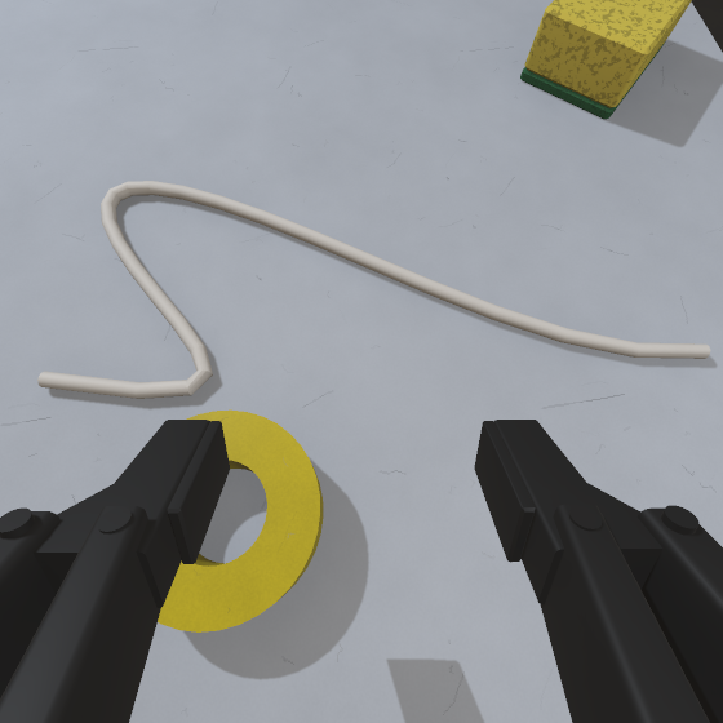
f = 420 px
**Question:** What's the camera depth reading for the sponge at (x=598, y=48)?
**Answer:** 22 cm.

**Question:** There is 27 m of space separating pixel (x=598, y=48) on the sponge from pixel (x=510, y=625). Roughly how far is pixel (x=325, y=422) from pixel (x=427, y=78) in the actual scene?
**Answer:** 22 cm.

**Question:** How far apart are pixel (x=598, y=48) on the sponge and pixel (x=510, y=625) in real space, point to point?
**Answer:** It looks closer to 27 cm, so I'd double-check that 27 m.

